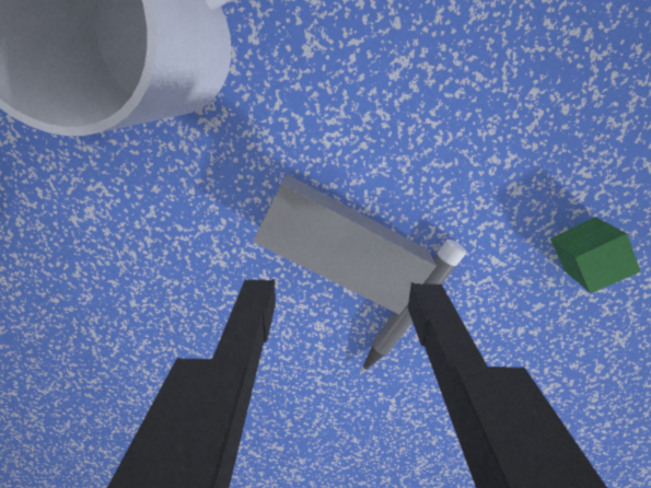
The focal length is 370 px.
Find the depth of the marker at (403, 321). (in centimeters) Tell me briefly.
Approximately 24.4 cm.

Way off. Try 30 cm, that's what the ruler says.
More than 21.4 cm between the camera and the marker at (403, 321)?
yes

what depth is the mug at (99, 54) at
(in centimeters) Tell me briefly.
Depth: 23.8 cm.

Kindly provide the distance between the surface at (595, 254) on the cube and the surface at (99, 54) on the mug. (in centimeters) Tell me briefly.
I get 35.2 cm.

